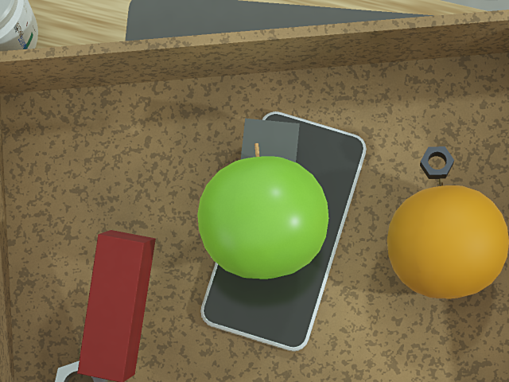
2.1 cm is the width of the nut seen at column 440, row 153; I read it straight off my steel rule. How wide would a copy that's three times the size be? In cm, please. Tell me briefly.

That would be 6.3 cm.

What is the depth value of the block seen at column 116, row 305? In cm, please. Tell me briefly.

That's 100.8 cm.

